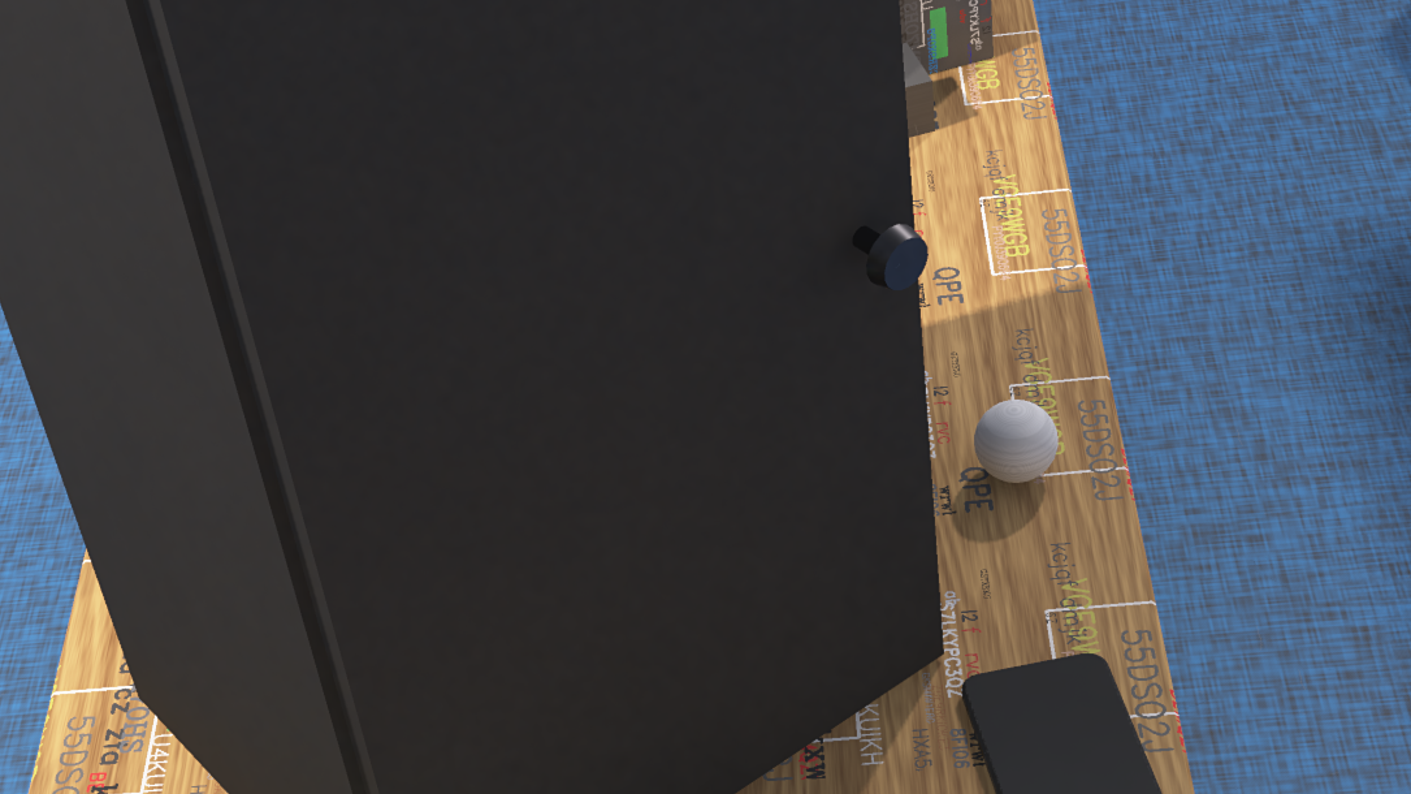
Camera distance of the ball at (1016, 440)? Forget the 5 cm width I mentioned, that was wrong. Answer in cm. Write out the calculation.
Real size: about 4.1 cm
Endpoints: (974, 441), (1056, 441)
Apparent size = 1056 - 974 = 82 px
Focal length: about 2660 px
Distance = focal length * real size / apparent size = 2660 * 4.1 / 82 = 133.0 cm
